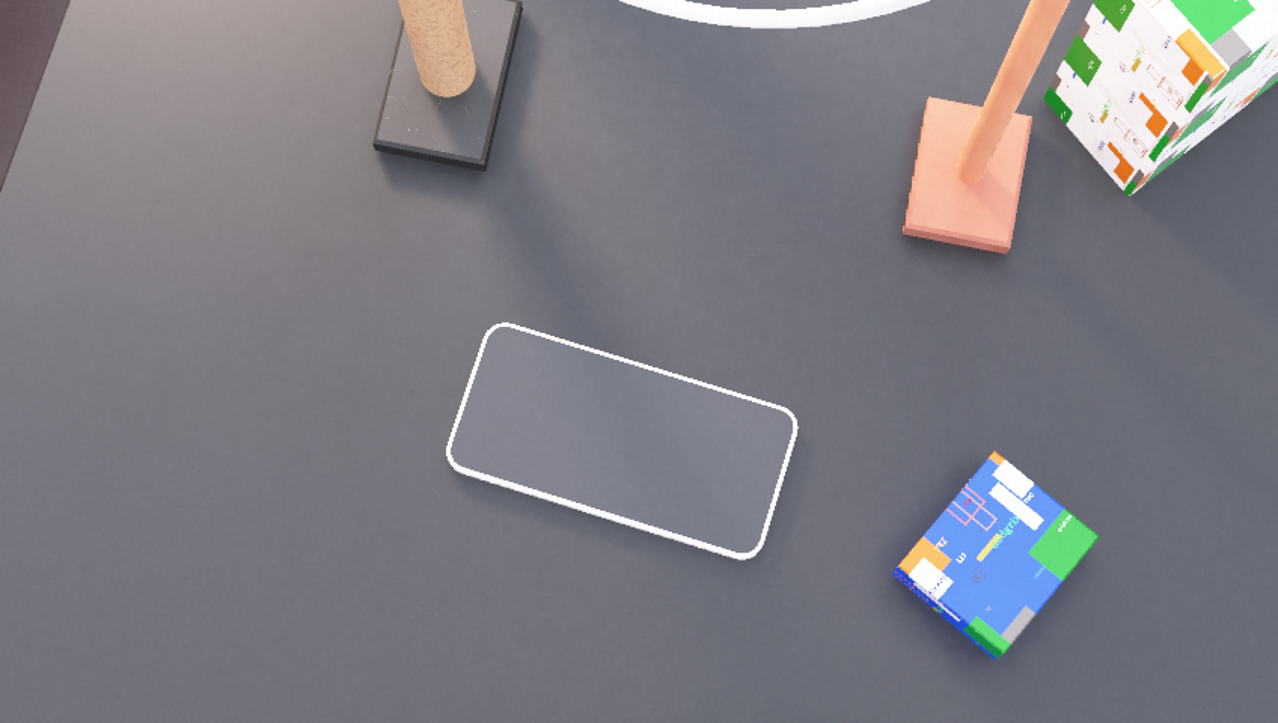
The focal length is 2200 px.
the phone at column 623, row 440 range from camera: 104.5 centimeters.
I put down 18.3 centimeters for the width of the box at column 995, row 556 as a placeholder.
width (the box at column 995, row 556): 6.1 centimeters.
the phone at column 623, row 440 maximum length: 15.6 centimeters.
